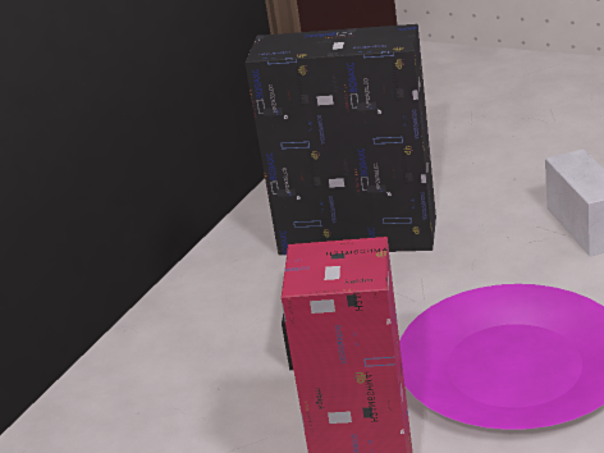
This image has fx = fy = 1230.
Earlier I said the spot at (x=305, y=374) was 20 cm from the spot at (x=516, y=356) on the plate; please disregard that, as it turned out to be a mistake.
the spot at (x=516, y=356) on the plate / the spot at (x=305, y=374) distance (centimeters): 26.8
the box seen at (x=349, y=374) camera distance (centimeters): 86.3
